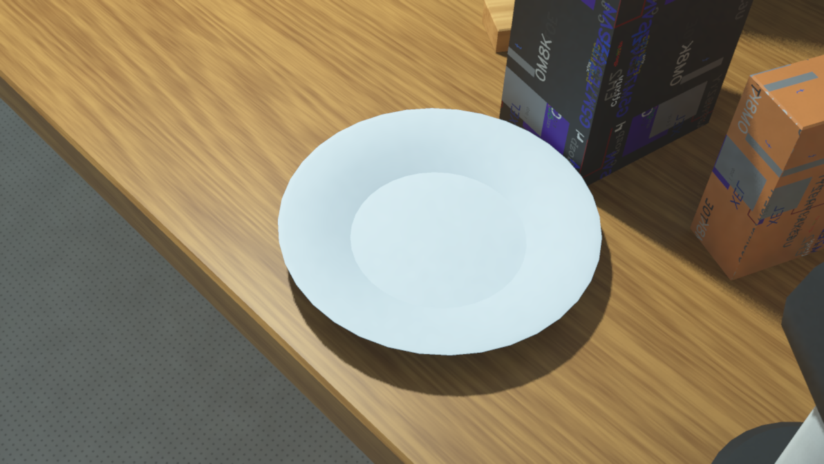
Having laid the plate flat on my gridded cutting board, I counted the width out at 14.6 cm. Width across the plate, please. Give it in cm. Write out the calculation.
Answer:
Real span = 14.6 cm (given)
No estimate is needed, so the answer is 14.6 cm.
